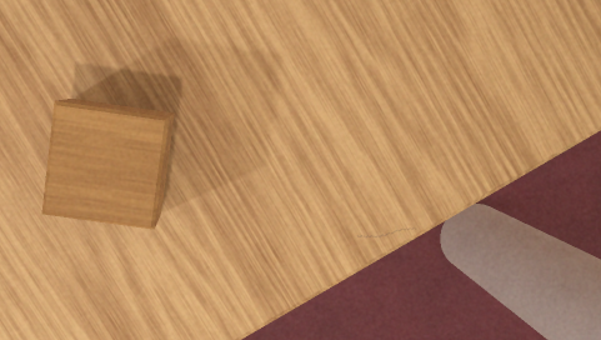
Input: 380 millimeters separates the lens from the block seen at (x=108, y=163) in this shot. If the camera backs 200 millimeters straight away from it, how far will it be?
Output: 580 millimeters
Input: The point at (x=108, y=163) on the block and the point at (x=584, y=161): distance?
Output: 1247 millimeters
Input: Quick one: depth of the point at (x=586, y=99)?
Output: 448 millimeters
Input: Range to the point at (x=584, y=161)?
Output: 1500 millimeters
